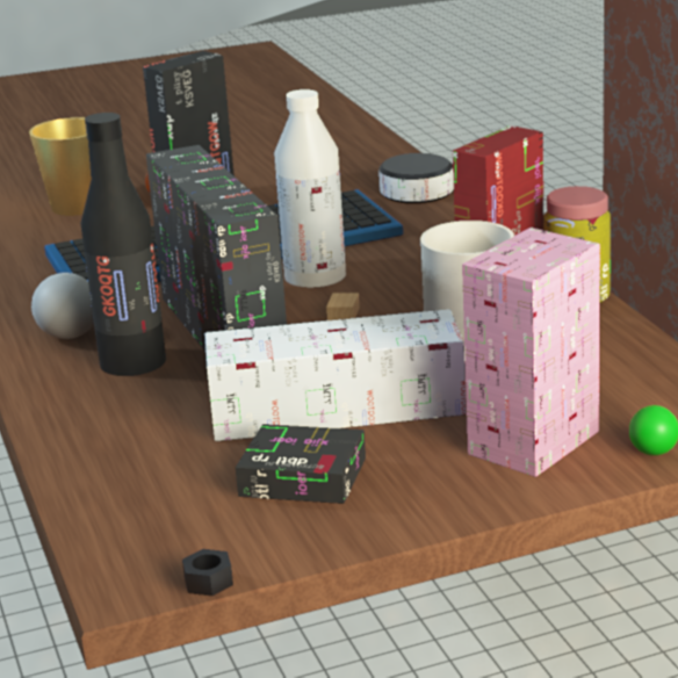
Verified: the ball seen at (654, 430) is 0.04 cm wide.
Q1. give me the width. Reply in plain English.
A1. It looks closer to 0.04 m, so I'd double-check that 0.04 cm.

